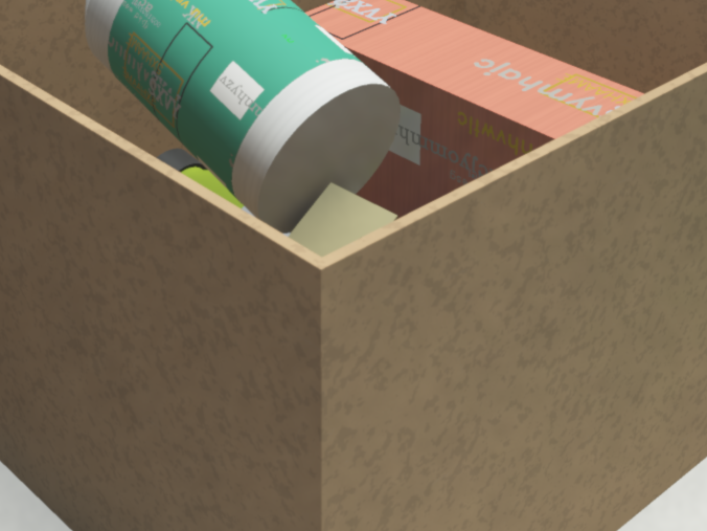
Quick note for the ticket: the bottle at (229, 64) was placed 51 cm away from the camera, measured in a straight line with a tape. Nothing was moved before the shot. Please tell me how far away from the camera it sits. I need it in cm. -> 51 cm
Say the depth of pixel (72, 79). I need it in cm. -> approximately 70.1 cm
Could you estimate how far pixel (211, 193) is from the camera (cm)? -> approximately 41.5 cm
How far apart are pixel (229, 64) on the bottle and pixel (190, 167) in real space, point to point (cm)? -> approximately 12.3 cm
